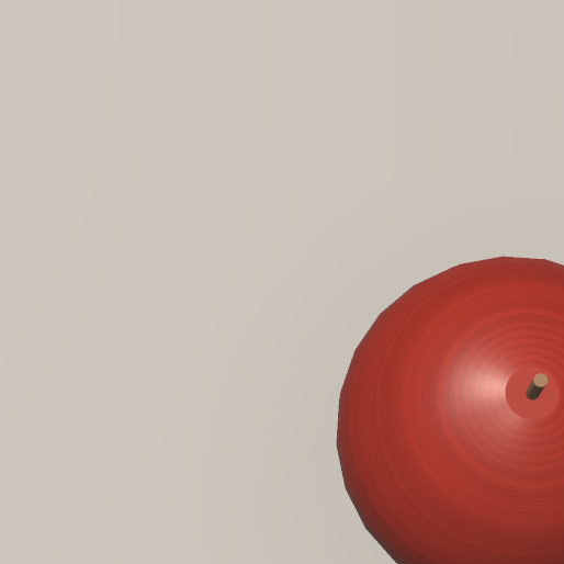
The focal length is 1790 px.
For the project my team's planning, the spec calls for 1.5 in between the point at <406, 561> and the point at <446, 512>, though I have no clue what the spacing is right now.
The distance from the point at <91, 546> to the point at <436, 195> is 4.3 in.
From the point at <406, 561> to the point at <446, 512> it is 0.8 in.
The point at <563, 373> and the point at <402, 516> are 1.6 in apart.
